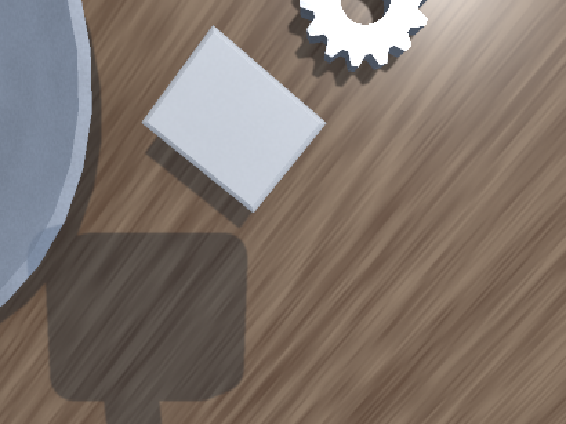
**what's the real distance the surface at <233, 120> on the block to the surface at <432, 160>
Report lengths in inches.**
2.3

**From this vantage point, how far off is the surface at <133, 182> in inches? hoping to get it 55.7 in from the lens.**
6.1

